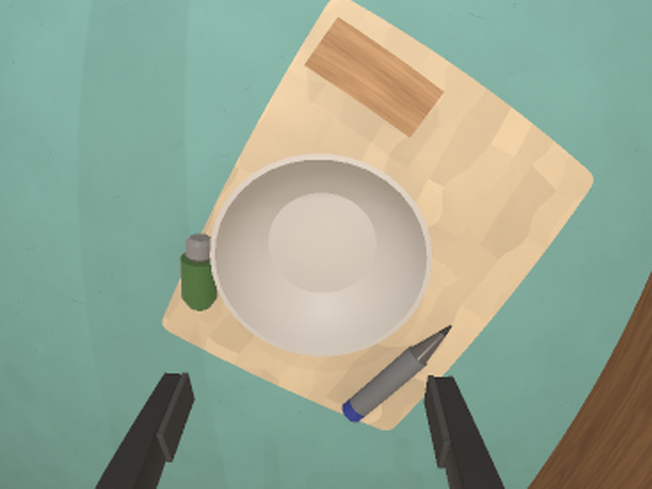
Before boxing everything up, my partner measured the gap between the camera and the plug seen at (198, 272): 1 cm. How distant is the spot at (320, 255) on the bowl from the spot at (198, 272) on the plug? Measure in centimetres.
7.7 cm
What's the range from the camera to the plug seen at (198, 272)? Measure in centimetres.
It looks closer to 26.2 cm, so I'd double-check that 1 cm.
